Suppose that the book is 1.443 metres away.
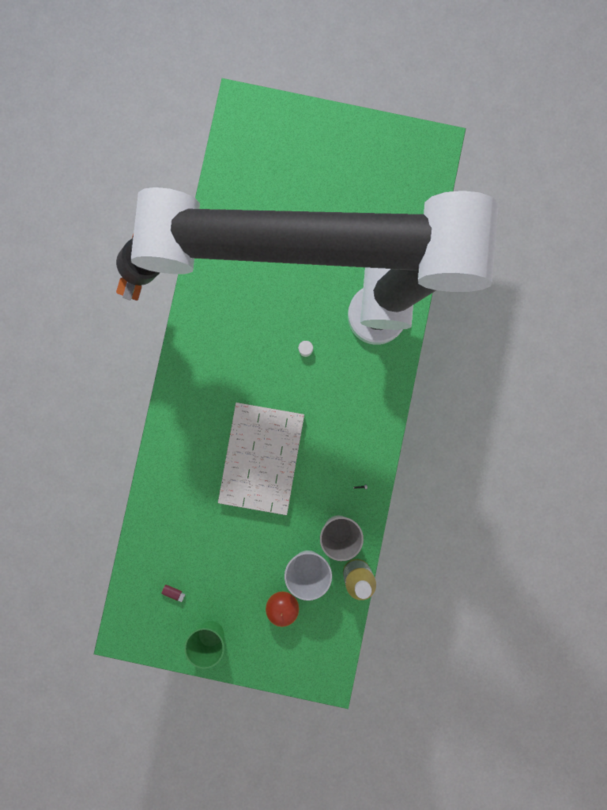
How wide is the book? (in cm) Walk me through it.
Depth = 144.3 cm (your figure)
Edge pixels: (227, 452), (295, 464)
Size in the image = √((295 − 227)² + (464 − 452)²) = 69 px
Focal length ≈ 600 px
True size = depth × size in the image / focal length = 144.3 × 69 / 600 = 16.6 cm
